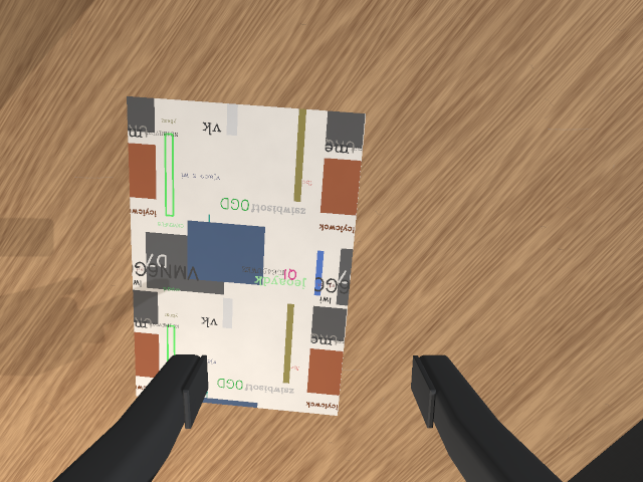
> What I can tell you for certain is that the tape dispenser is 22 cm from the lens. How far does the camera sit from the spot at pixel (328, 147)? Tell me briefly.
Close to 36.1 cm.
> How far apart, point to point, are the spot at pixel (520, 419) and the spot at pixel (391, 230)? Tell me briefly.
Looks like 23.5 cm.
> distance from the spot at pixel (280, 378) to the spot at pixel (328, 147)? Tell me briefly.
Roughly 23.2 cm.
